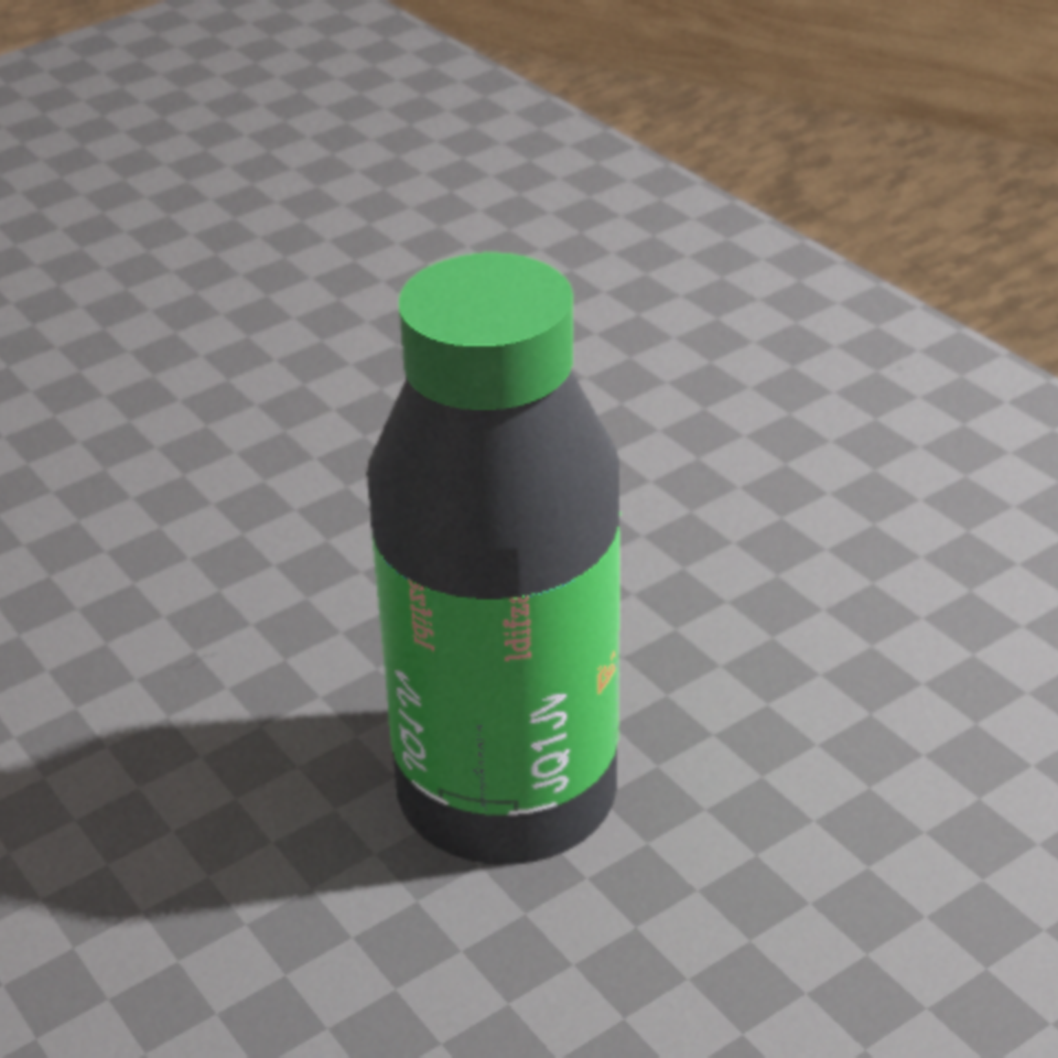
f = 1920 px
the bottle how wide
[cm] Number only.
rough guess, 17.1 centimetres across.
4.5

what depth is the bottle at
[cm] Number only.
33.8

